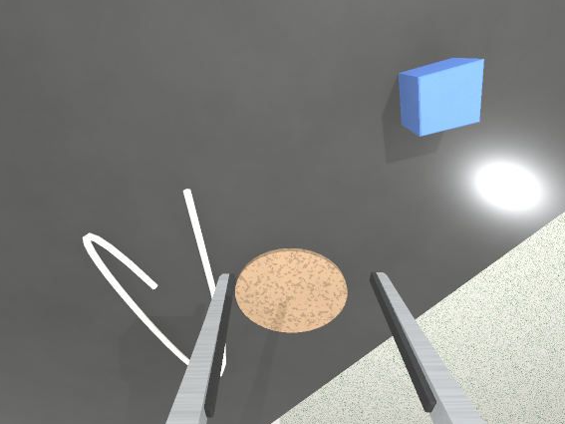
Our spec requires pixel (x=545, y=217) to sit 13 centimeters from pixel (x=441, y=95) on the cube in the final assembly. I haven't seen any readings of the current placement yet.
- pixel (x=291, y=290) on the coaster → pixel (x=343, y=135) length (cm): 13.1
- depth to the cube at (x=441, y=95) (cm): 13.5
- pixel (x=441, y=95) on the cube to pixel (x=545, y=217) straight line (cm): 14
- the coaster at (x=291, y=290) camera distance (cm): 23.4
